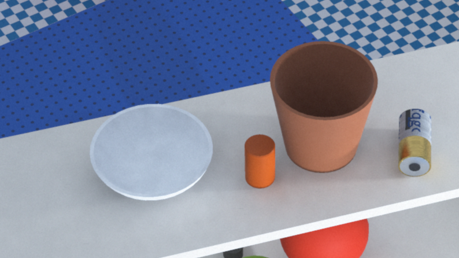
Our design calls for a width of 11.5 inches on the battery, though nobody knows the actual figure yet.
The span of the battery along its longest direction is 2.2 inches.
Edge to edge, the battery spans 1 inch.
